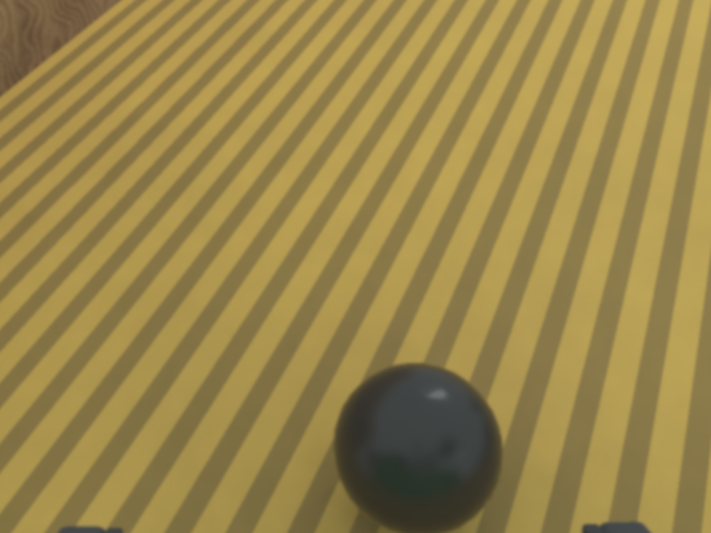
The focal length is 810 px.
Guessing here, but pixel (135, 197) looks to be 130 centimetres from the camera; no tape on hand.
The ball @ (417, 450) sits 20 centimetres from the camera.
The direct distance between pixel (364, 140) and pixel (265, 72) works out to 8 centimetres.
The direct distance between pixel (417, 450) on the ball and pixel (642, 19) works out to 31 centimetres.
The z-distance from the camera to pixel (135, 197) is 33 centimetres.
